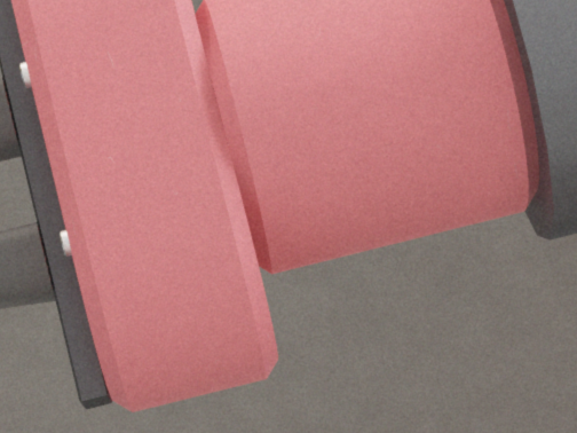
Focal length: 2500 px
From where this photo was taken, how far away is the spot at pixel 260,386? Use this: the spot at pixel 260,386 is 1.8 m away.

The camera depth at the spot at pixel 260,386 is 1.8 m.

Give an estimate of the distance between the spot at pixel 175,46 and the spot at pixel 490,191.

Measured point to point, the spot at pixel 175,46 and the spot at pixel 490,191 are 0.067 m apart.

